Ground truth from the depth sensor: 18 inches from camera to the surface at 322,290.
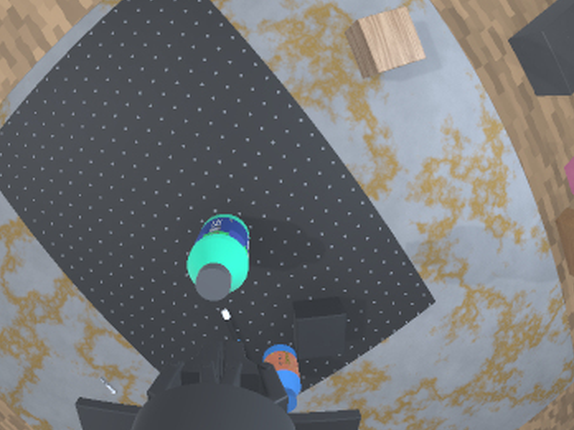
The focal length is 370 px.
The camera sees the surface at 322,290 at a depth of 18 inches.
